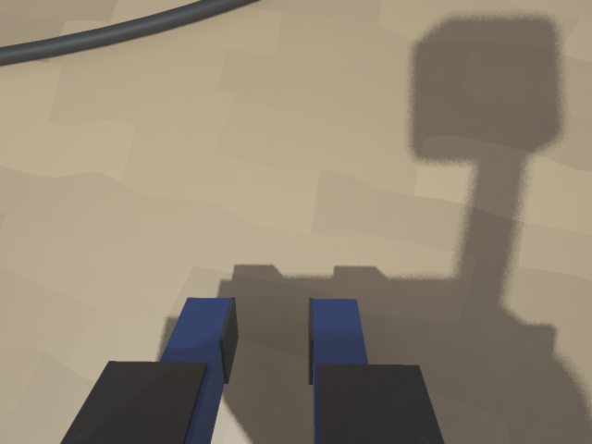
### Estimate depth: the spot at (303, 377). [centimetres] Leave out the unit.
13.9

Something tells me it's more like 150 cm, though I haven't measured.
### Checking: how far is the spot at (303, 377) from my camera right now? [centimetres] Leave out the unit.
13.9

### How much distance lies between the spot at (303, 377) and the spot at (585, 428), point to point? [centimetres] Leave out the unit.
9.1

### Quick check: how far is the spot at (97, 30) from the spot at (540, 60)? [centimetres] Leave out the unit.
17.6

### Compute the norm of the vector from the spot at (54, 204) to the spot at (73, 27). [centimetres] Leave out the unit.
7.8

